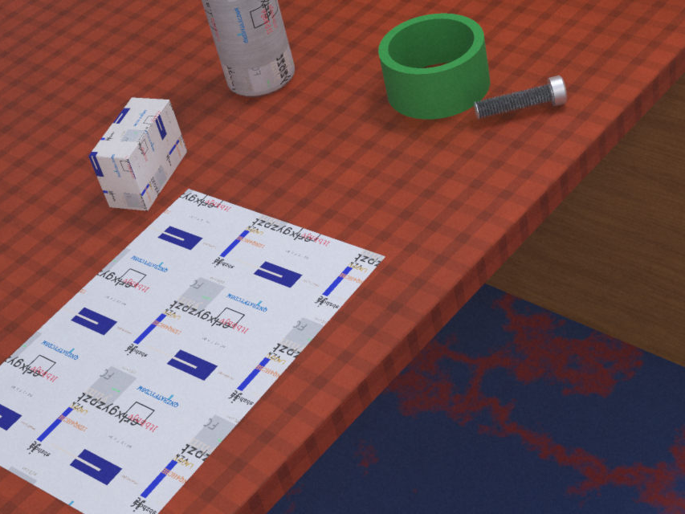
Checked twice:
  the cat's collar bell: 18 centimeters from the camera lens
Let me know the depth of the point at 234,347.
about 93.5 centimeters
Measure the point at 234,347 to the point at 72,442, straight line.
about 13.6 centimeters
